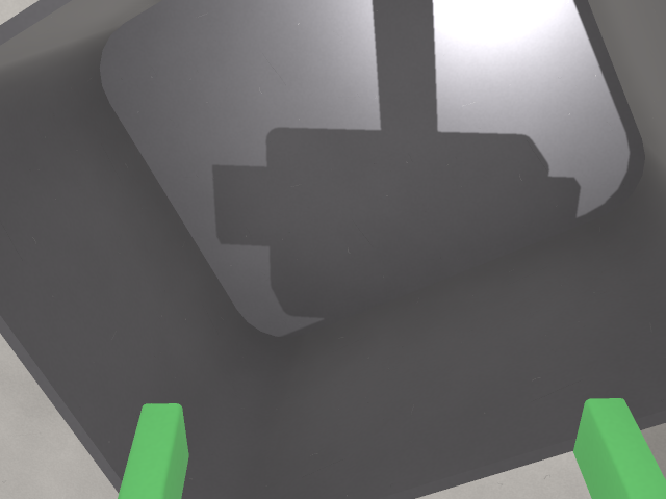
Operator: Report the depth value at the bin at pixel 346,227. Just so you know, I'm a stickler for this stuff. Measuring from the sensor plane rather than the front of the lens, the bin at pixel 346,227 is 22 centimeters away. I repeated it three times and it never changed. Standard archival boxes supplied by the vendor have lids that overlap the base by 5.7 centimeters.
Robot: 22 centimeters.
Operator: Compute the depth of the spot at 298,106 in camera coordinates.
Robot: ~20.7 centimeters.
